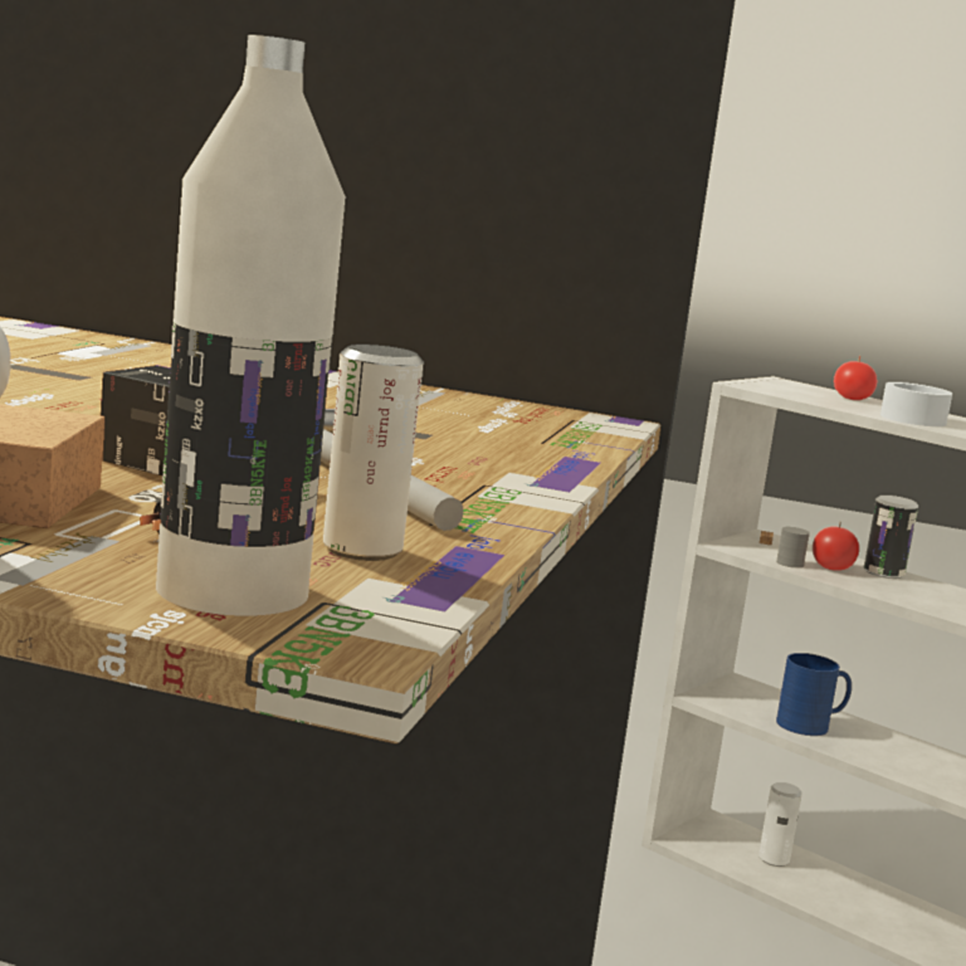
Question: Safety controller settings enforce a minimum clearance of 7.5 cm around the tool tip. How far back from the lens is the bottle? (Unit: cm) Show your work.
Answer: Actual size ≈ 31.1 cm
Opposite edges: (234, 614), (274, 38)
Size in the image = √((274 - 234)² + (614 - 38)²) = 577 px
Focal length ≈ 1430 px
Distance from the camera = focal length × actual size / size in the image = 1430 × 31.1 / 577 = 77.1 cm
